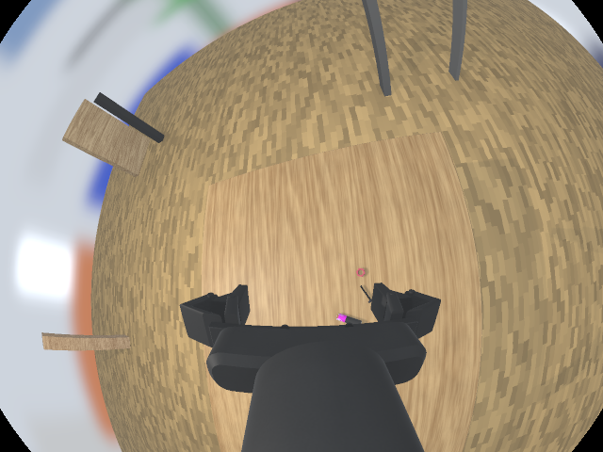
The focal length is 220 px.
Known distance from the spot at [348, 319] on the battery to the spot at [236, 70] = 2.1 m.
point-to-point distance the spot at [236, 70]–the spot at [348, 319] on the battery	2.1 m
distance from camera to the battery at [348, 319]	0.29 m
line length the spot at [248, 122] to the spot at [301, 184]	1.105 m
